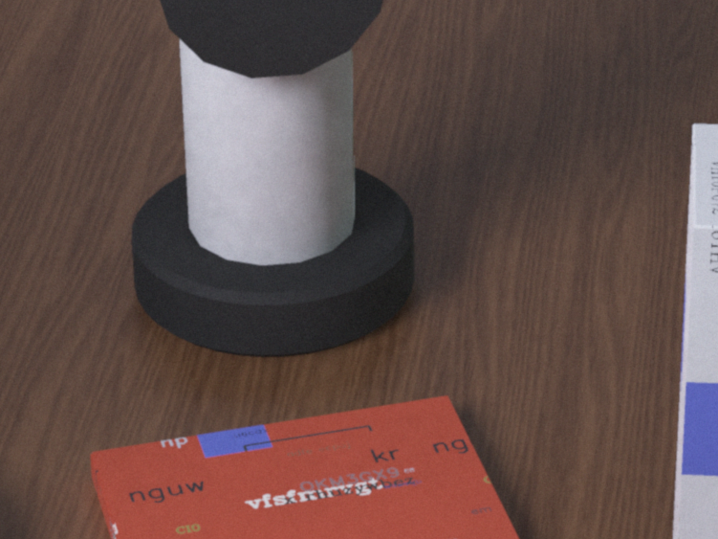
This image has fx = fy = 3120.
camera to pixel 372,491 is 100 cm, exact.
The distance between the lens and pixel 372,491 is 100 cm.
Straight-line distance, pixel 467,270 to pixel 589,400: 9 cm.
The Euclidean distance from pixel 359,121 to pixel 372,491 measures 26 cm.
